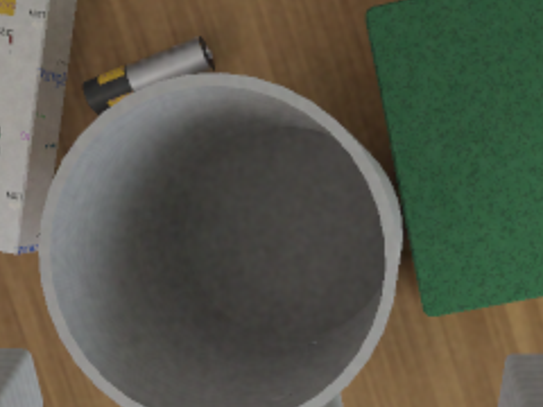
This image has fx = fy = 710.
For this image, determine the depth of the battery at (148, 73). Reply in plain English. The camera sees the battery at (148, 73) at a depth of 11.2 inches.
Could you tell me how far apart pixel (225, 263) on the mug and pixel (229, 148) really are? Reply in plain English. The distance from pixel (225, 263) on the mug to pixel (229, 148) is 1.8 inches.
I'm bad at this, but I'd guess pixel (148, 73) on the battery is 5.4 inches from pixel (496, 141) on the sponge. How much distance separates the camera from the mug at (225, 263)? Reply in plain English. The camera is separated from the mug at (225, 263) by 11.4 inches.
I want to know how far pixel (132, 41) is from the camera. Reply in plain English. The z-distance from the camera to pixel (132, 41) is 11.8 inches.
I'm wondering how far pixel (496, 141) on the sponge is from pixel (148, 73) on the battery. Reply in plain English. Taking depth into account, pixel (148, 73) on the battery and pixel (496, 141) on the sponge are 5.3 inches apart.
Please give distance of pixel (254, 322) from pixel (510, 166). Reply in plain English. Pixel (254, 322) and pixel (510, 166) are 4.6 inches apart.
